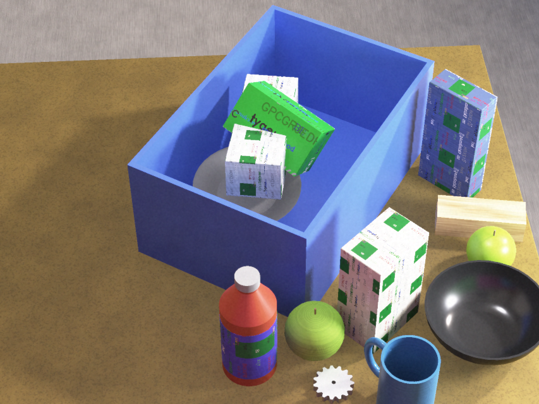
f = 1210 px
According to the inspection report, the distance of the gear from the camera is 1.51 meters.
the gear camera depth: 1.51 meters
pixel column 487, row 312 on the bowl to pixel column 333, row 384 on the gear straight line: 0.24 meters
